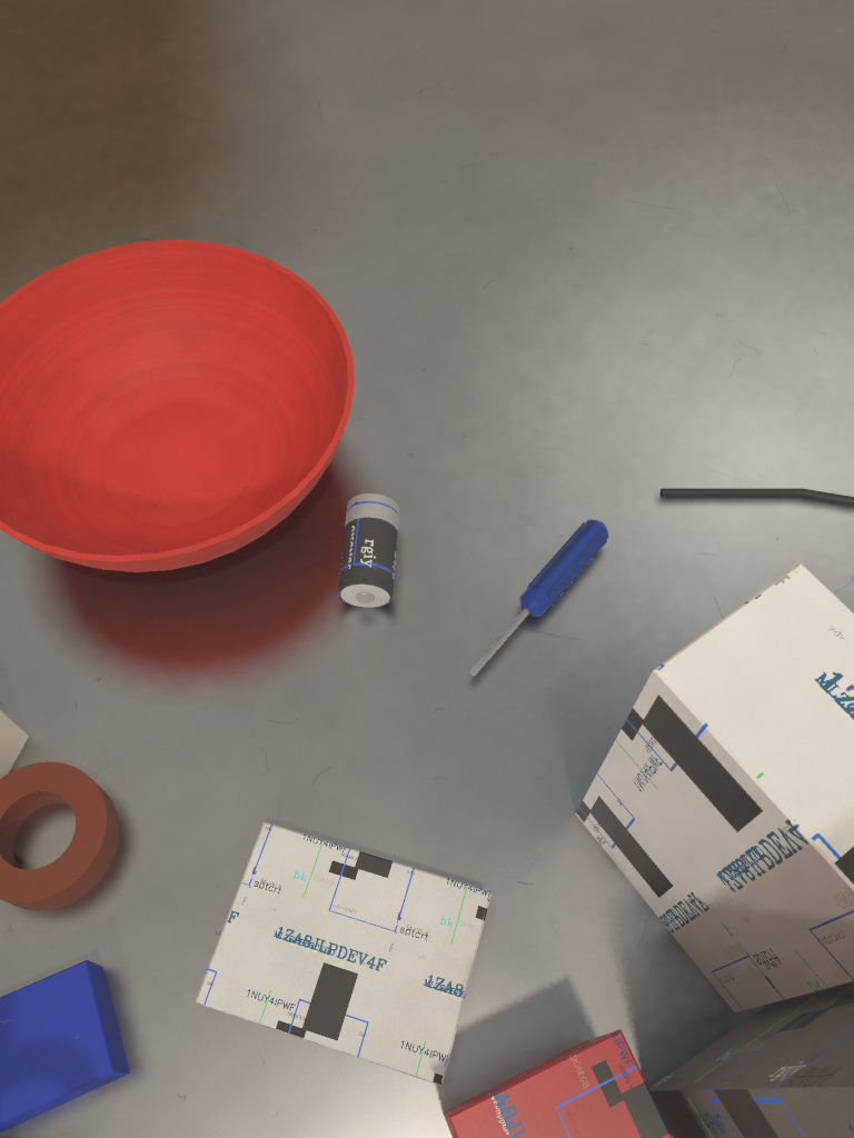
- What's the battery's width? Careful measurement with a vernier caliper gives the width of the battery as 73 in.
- Roughly 1 in. The 73 in figure must have the wrong number or unit.
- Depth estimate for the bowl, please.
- 20.3 in.
